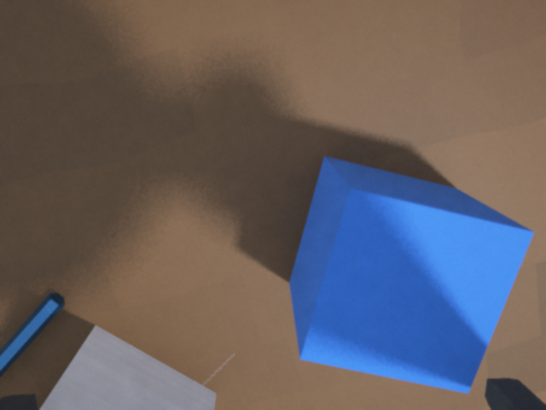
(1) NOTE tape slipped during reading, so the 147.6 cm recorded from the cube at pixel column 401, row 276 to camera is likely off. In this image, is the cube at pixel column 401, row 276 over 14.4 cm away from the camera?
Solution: nope
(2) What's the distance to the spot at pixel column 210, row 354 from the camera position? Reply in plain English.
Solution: About 14.1 cm.
